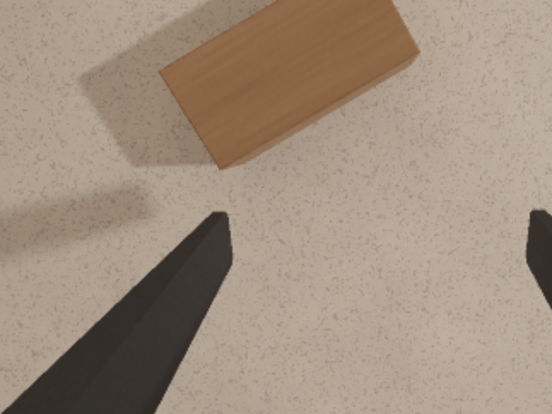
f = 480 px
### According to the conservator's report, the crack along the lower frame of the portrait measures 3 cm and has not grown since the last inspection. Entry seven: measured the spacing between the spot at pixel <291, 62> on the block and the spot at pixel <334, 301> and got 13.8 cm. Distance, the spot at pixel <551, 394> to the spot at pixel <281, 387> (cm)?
~16 cm

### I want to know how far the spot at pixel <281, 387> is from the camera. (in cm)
~29.4 cm

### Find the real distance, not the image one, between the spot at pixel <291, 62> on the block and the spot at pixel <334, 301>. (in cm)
13.8 cm

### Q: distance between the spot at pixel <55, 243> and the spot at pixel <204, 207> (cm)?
~8.4 cm

